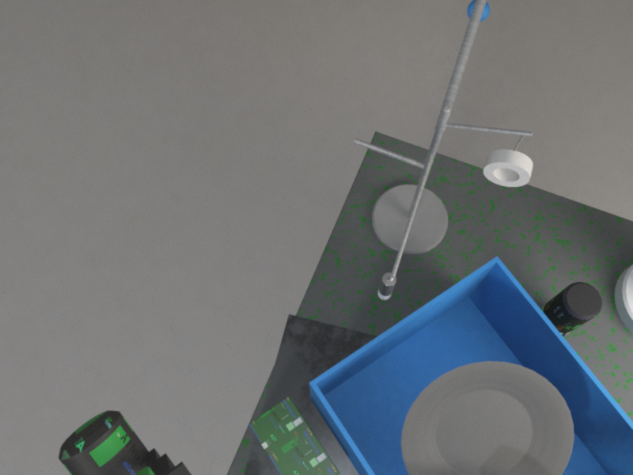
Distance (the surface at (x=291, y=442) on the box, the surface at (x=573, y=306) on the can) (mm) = 422
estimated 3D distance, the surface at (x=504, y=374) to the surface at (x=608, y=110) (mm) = 1494
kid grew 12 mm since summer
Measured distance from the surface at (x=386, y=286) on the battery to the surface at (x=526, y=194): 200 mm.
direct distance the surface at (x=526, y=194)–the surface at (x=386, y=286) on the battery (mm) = 200
